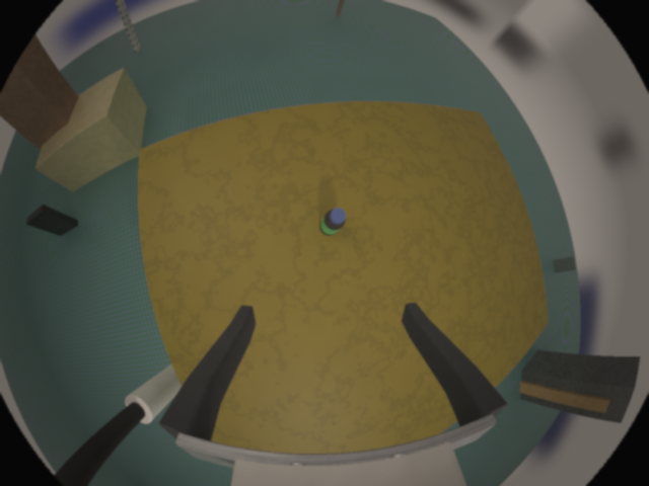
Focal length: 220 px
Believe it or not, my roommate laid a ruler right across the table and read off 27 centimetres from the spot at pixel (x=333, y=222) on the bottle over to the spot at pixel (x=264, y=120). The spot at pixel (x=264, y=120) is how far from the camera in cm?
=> around 39.7 centimetres
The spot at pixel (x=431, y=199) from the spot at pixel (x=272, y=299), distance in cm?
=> around 37.9 centimetres
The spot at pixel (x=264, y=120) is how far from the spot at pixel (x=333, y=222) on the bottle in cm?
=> 27 centimetres
